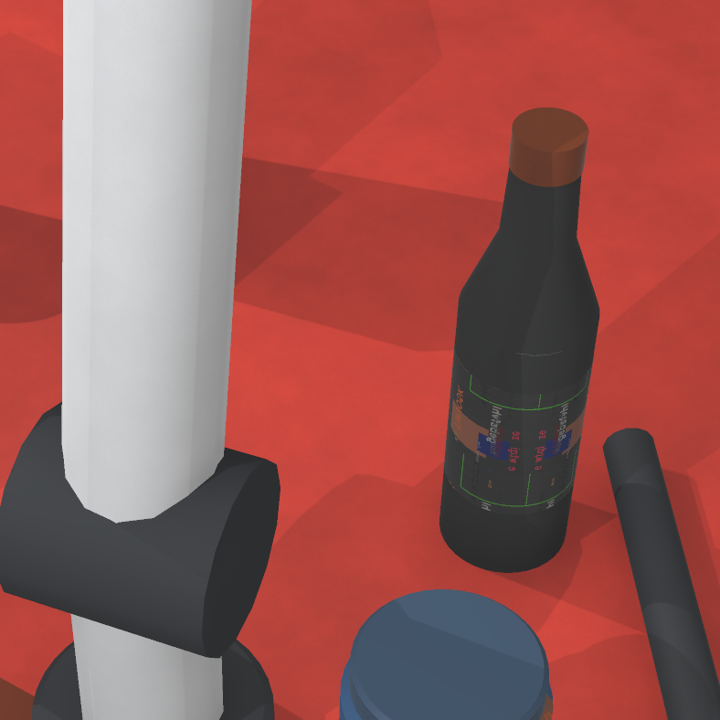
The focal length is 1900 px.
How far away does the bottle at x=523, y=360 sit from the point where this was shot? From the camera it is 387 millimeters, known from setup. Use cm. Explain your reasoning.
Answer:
Distance from the camera = 38.7 cm (given)
So the depth is 38.7 cm.
